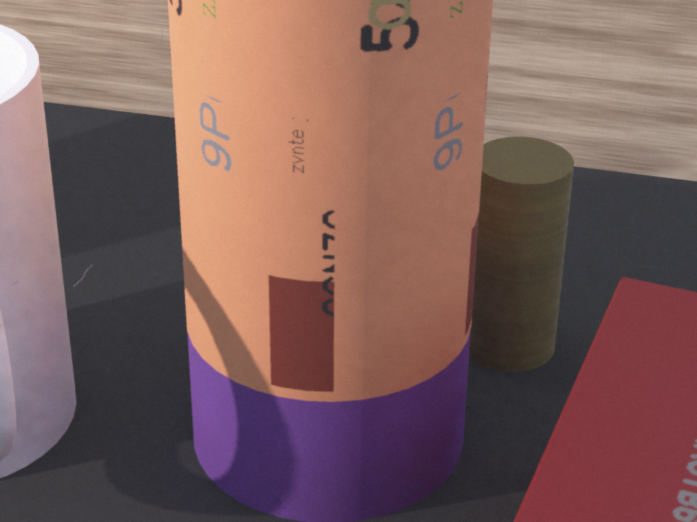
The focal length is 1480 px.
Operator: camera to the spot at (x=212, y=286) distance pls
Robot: 36.2 centimetres
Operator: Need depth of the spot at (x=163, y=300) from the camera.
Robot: 47.4 centimetres
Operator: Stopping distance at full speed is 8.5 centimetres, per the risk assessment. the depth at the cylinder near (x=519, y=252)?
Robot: 42.1 centimetres
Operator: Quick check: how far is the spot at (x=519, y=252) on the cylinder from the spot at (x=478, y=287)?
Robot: 2 centimetres
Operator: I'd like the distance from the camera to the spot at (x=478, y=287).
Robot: 43.4 centimetres
